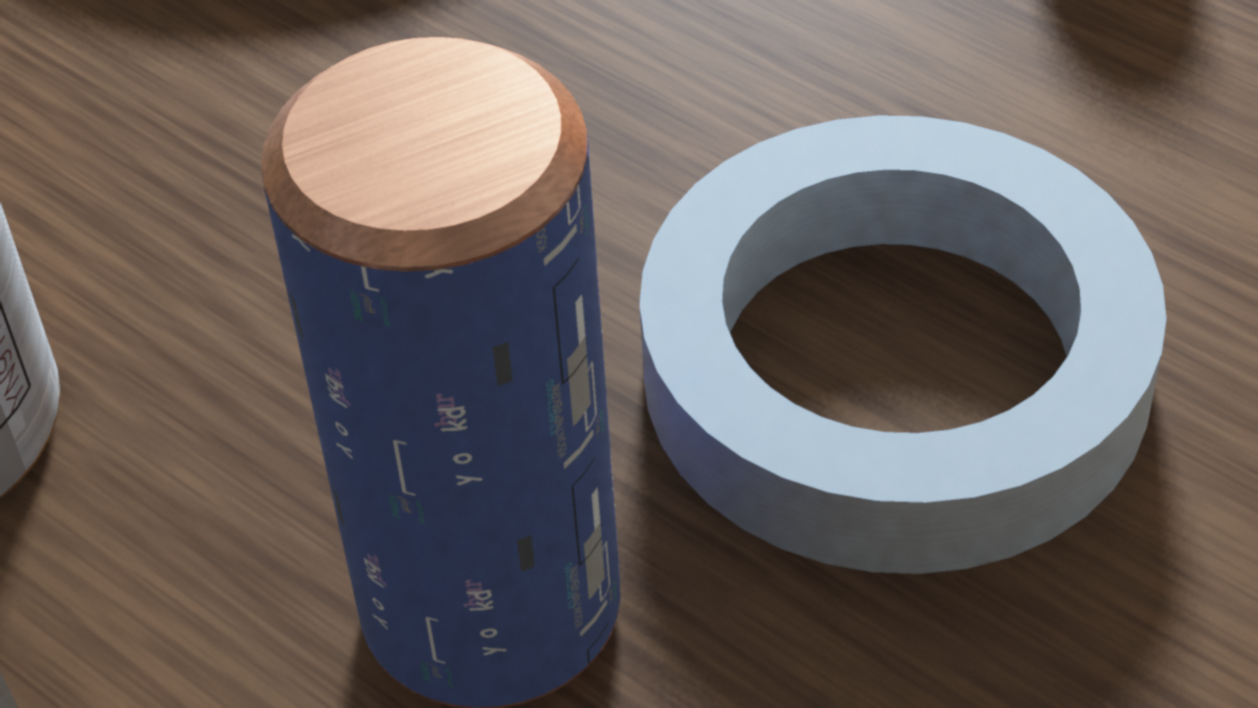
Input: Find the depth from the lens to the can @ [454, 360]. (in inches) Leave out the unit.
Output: 14.9
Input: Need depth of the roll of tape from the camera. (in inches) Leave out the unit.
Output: 18.3
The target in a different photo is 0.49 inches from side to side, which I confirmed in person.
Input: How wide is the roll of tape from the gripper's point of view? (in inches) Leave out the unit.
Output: 4.3
